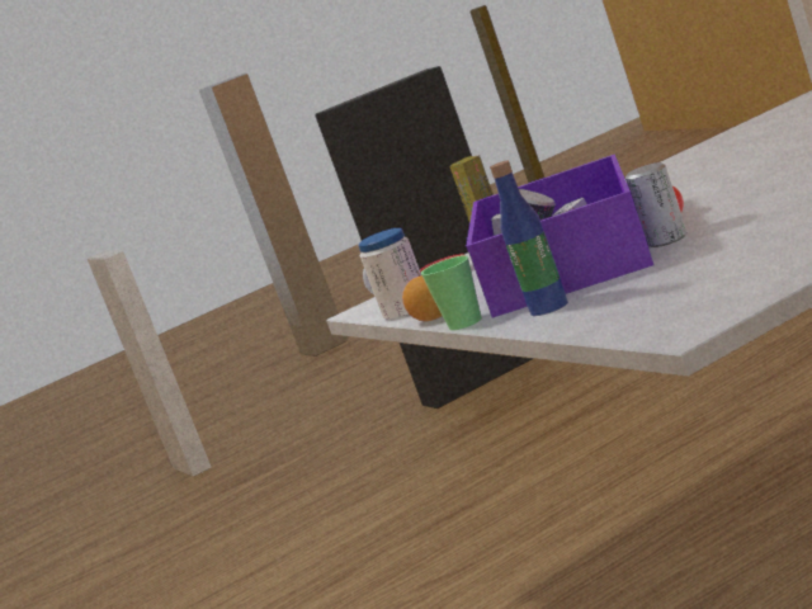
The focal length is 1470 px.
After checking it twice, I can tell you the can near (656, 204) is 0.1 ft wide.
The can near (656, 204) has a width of 0.1 ft.
